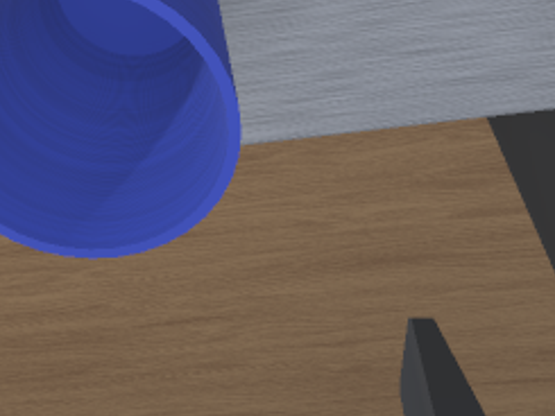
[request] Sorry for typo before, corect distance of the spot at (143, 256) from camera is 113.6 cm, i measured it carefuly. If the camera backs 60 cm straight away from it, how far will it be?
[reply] 173.6 cm.
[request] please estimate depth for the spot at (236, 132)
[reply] 18.3 cm.
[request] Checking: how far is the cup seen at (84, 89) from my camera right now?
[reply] 24.5 cm.
